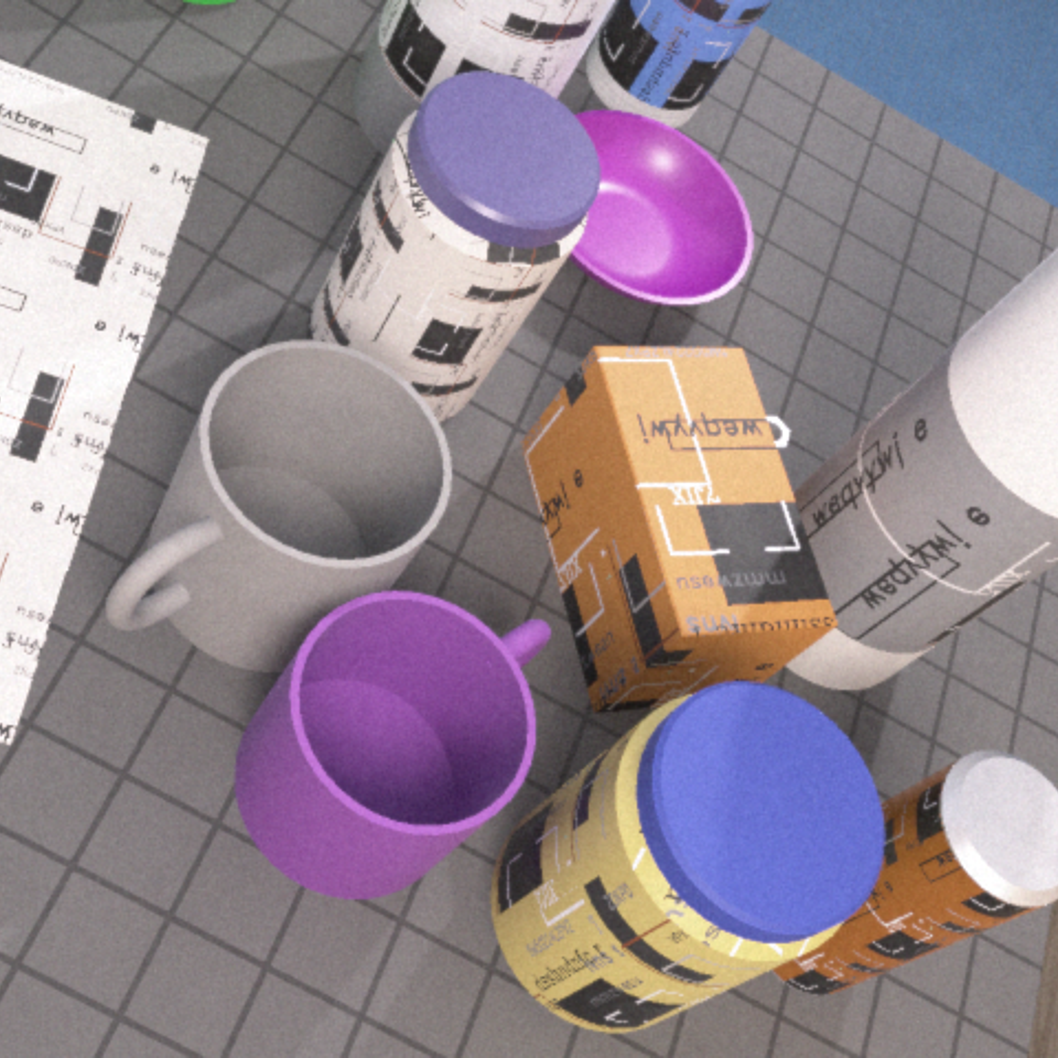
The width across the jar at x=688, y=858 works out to 8.6 centimetres.
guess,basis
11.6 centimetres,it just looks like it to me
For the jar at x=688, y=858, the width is 8.6 centimetres.
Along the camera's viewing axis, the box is 60.8 centimetres out.
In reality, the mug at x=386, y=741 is 9.5 centimetres wide.
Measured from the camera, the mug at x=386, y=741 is 60.7 centimetres away.
